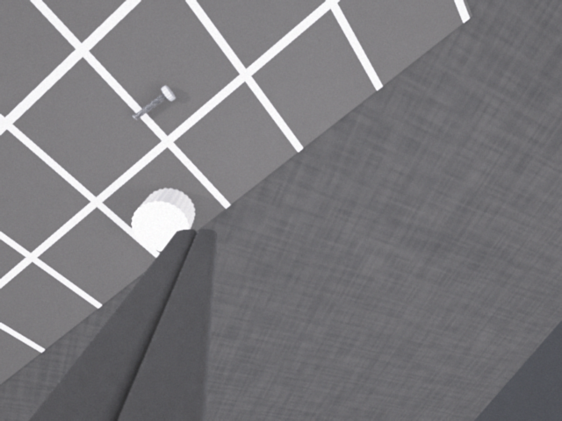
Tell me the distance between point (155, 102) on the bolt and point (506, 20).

0.189 m.

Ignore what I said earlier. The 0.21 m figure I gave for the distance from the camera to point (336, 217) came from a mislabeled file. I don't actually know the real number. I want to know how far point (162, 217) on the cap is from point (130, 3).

0.1 m.

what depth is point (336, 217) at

0.191 m.

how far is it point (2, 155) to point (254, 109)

0.132 m.

